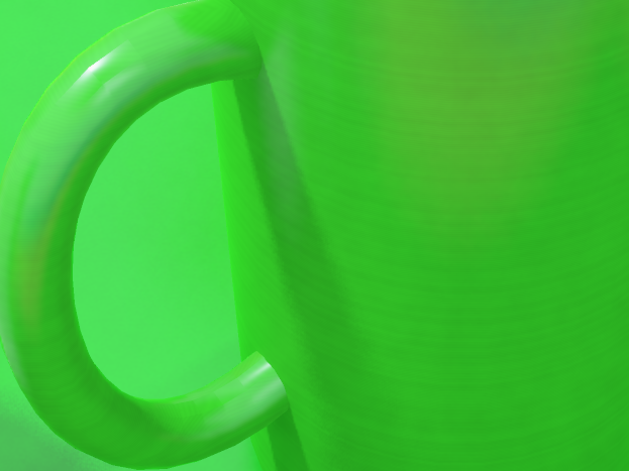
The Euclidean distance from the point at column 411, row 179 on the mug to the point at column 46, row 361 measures 0.051 m.
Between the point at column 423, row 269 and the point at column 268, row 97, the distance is 0.029 m.
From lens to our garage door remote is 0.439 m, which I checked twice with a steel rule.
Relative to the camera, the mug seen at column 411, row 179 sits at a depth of 0.189 m.
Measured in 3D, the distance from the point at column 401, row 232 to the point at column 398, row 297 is 0.012 m.
